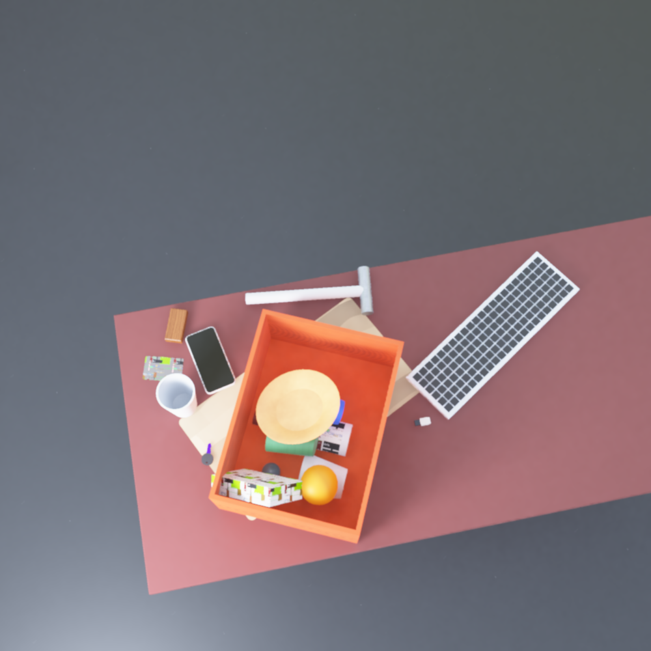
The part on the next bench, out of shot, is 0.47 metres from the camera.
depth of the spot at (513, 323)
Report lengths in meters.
1.96
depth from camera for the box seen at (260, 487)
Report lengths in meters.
1.67
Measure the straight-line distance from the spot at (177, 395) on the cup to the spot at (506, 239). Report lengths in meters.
1.35
